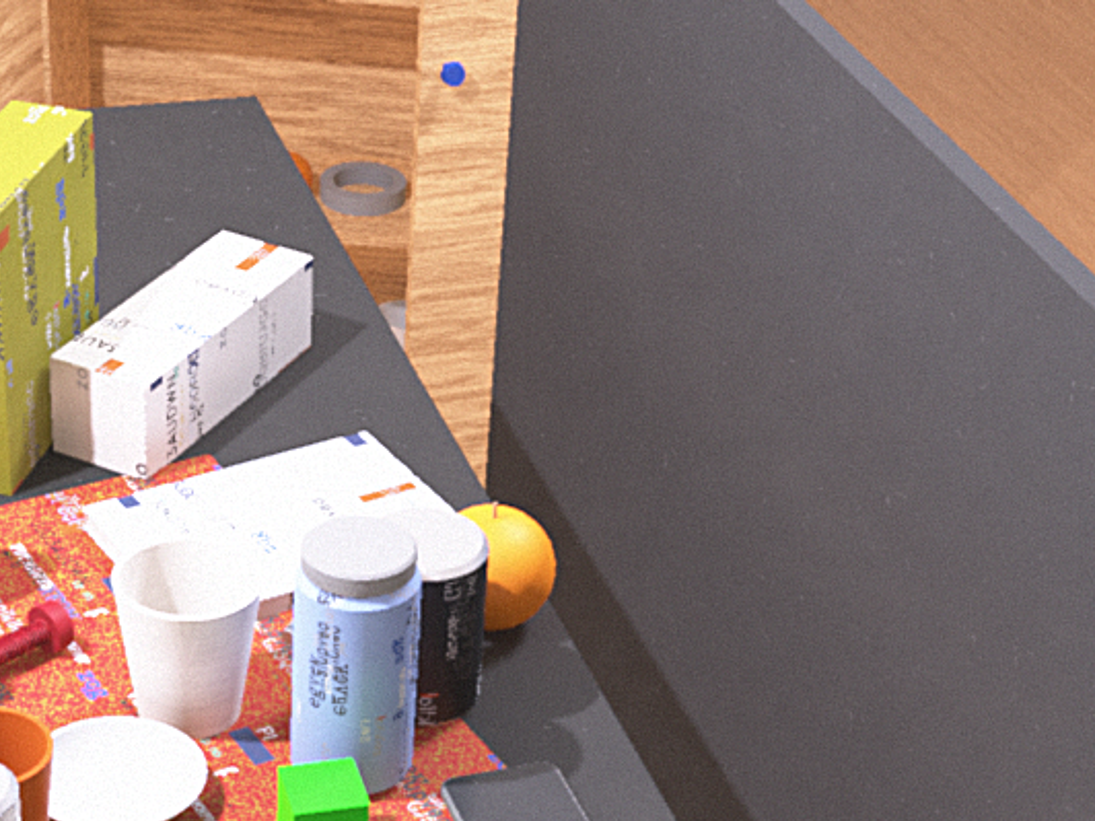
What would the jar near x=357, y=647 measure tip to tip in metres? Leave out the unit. 0.14
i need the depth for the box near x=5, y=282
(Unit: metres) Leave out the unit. 1.62
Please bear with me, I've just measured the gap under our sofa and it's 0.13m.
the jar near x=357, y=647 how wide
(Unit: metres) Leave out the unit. 0.07
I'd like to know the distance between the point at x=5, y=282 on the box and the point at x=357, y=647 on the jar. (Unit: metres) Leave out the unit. 0.39
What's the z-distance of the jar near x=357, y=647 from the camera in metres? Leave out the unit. 1.4
